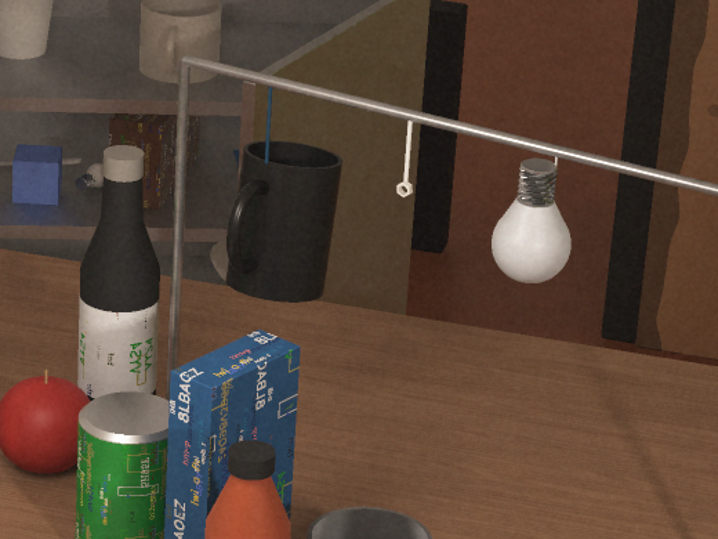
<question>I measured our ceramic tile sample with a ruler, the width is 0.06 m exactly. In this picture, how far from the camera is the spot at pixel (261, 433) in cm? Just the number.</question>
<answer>195</answer>
